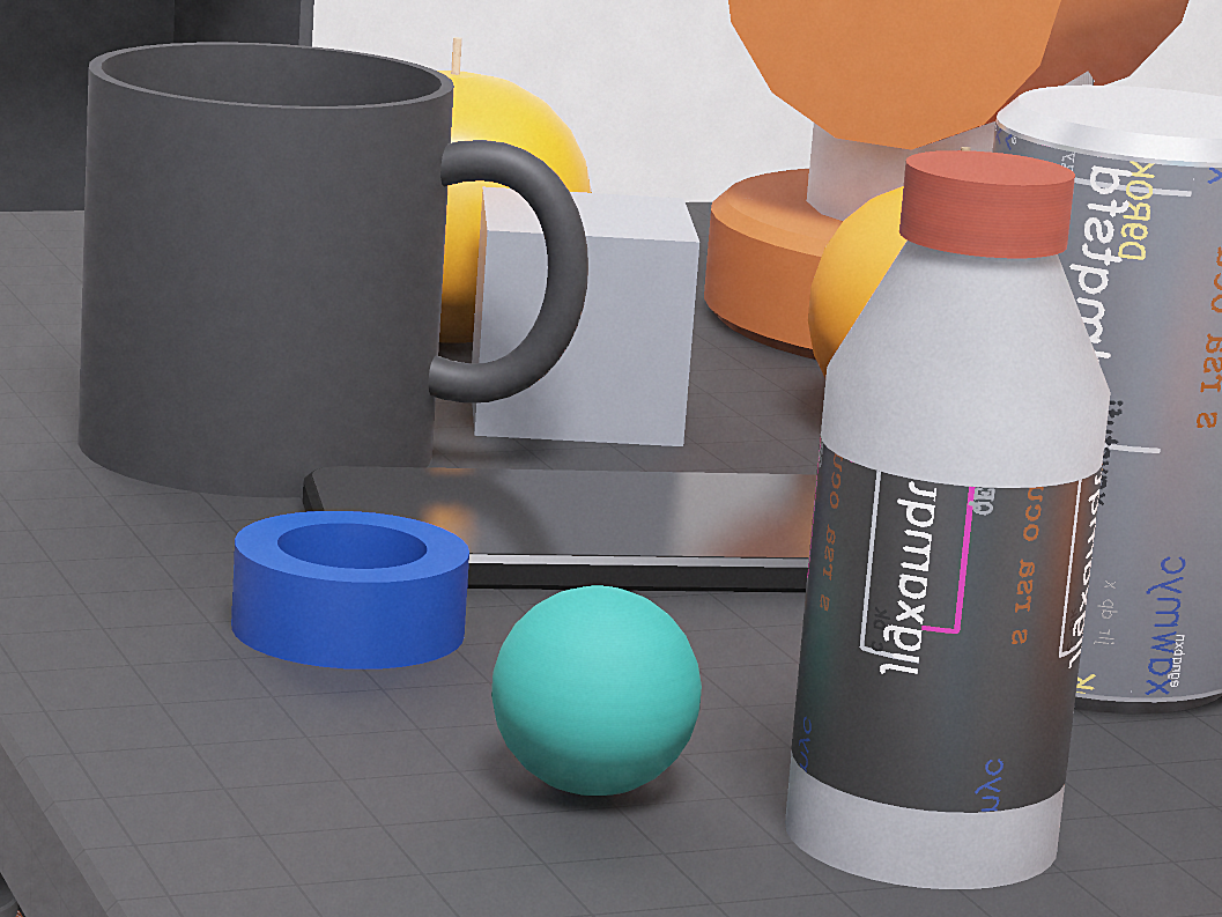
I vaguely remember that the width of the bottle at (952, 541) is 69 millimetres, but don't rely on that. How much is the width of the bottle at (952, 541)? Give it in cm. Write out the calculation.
Distance from the camera ≈ 63.7 cm
Opposite edges: (814, 504), (1093, 535)
Size in the image = sqrt((1093 - 814)^2 + (535 - 504)^2) = 281 px
Focal length ≈ 3530 px
True size = distance from the camera * size in the image / focal length = 63.7 * 281 / 3530 = 5.1 cm
